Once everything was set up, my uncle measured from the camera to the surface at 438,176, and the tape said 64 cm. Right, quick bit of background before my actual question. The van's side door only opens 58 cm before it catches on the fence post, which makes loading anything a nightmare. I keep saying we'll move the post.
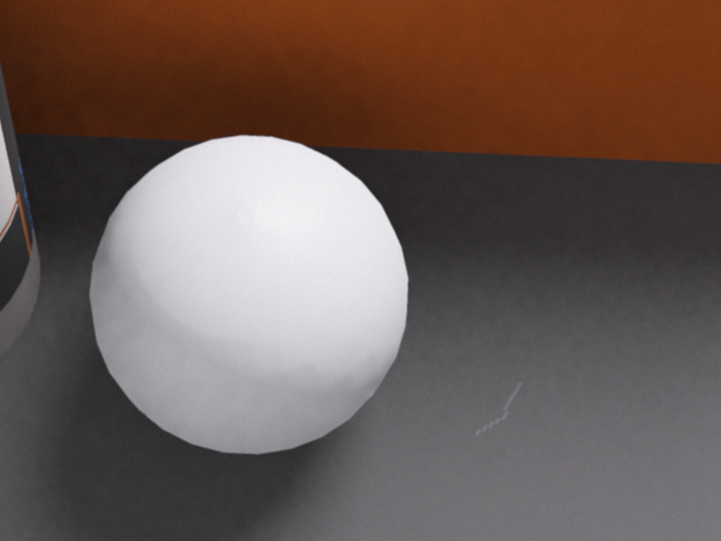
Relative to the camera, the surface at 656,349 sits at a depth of 61.6 cm.
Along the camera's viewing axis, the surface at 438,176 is 64 cm out.
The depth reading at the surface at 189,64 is 61 cm.
